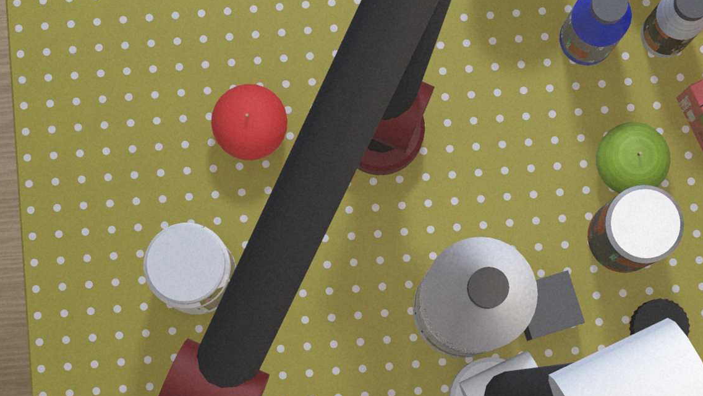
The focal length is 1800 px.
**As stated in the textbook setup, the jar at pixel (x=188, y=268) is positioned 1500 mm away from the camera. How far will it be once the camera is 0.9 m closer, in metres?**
0.6

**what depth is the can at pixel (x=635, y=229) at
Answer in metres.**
1.52

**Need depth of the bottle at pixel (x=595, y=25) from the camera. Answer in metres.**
1.54

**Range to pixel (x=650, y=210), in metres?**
1.52

